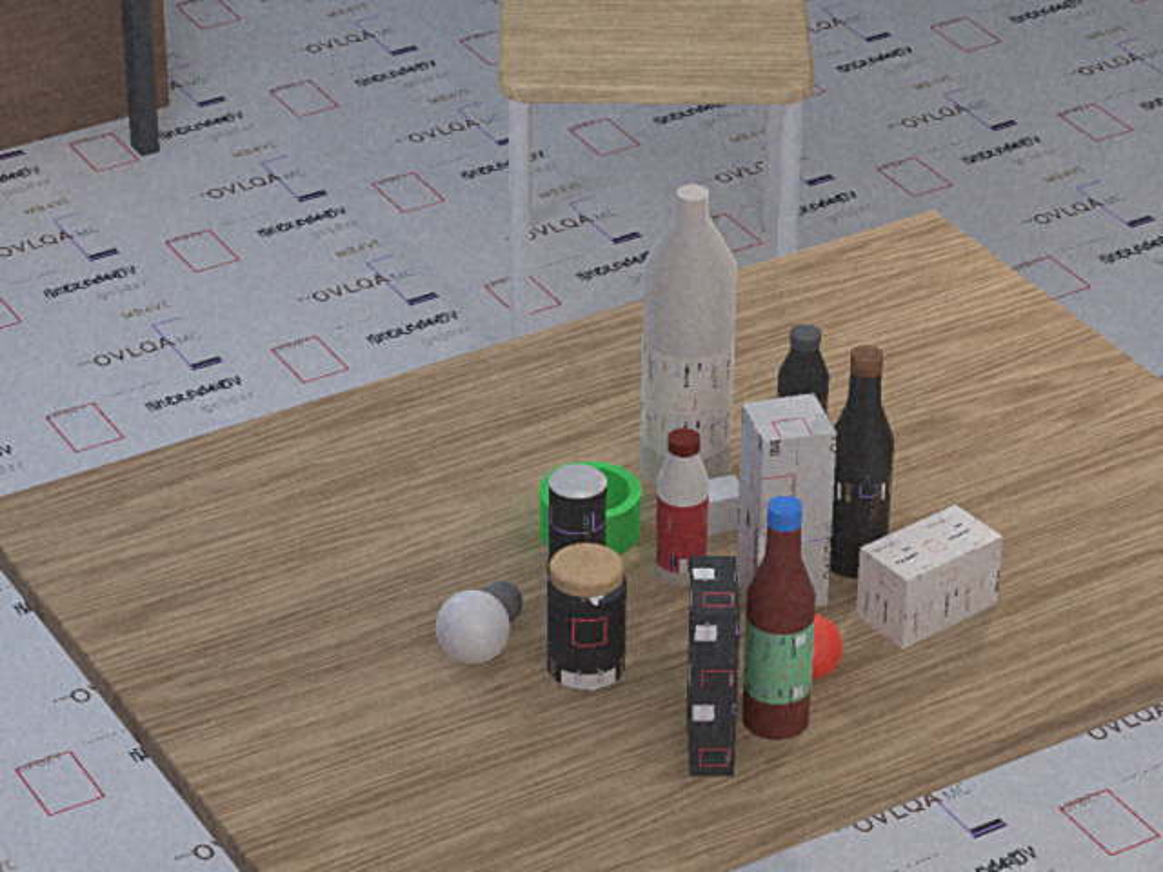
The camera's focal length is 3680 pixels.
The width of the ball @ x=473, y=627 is 6 centimetres.
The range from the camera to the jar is 326 centimetres.
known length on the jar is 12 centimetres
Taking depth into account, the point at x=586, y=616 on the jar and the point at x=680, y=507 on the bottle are 17 centimetres apart.
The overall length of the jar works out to 12 centimetres.
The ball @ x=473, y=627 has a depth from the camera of 302 centimetres.
